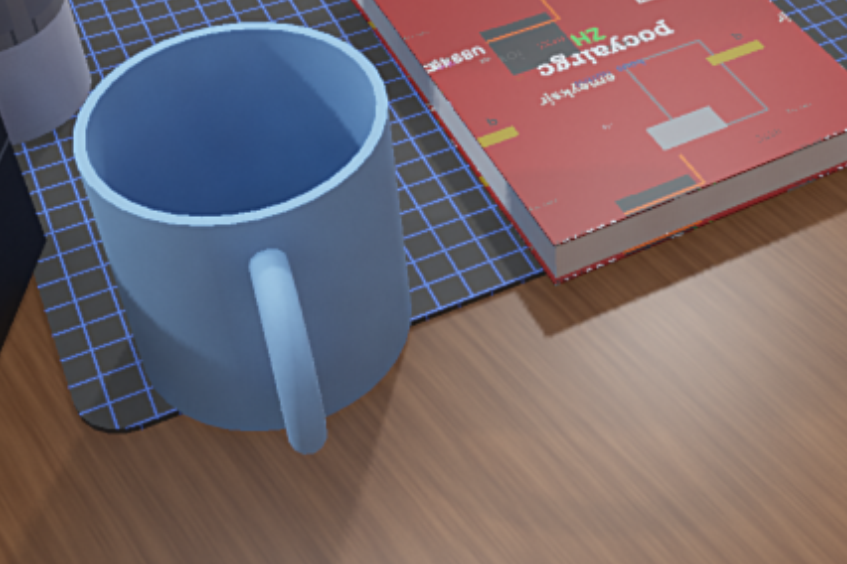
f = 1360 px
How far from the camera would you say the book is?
49.1cm
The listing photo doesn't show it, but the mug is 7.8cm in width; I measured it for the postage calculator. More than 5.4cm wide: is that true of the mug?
Yes
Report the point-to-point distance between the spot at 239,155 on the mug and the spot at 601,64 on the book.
13.4cm
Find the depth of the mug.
42.5cm
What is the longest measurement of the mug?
11.7cm
